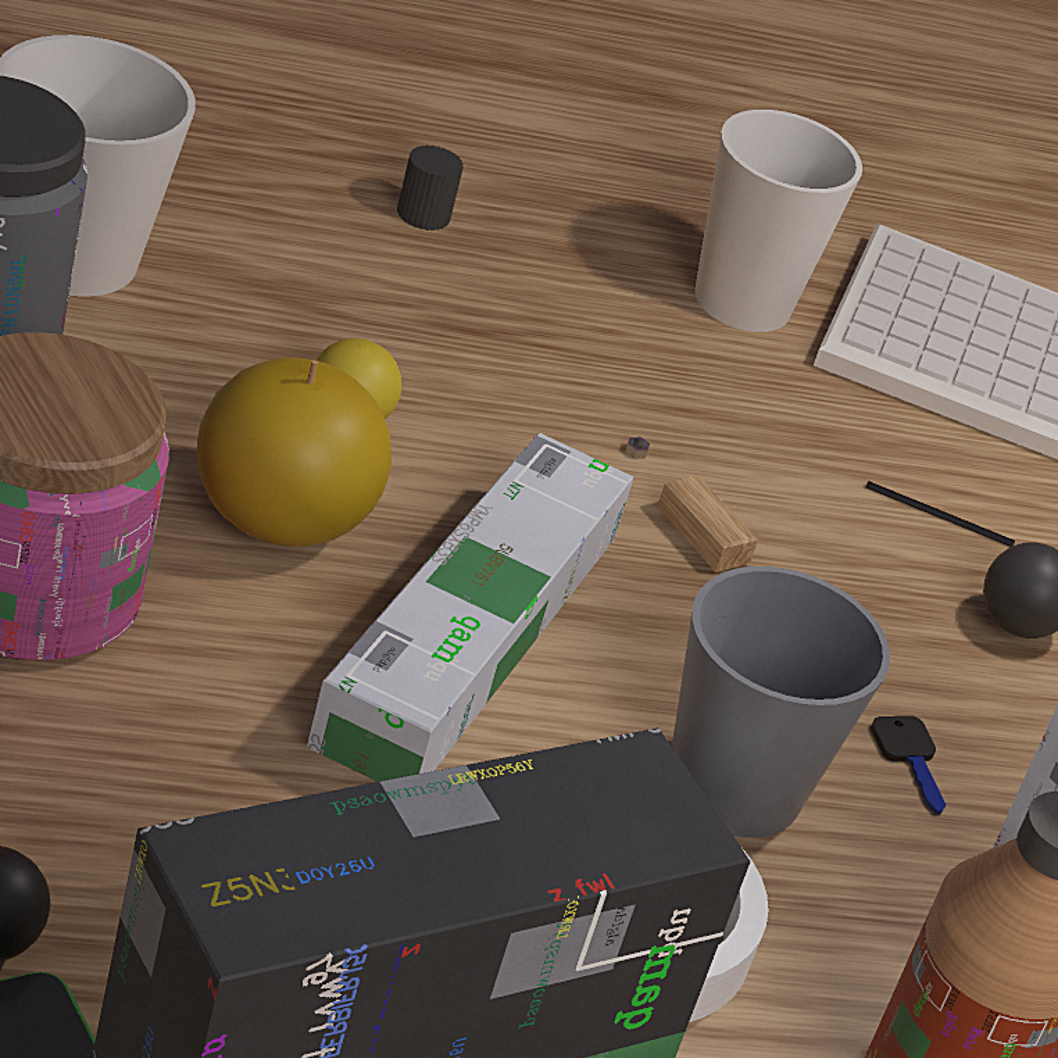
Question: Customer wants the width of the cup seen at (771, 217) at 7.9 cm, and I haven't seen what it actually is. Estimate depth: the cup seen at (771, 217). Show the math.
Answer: Real size ≈ 6.0 cm
Endpoints: (709, 211), (832, 232)
Size in the image = √((832 - 709)² + (232 - 211)²) = 125 px
Focal length ≈ 2970 px
Distance from the camera = focal length × real size / size in the image = 2970 × 6.0 / 125 = 142.6 cm
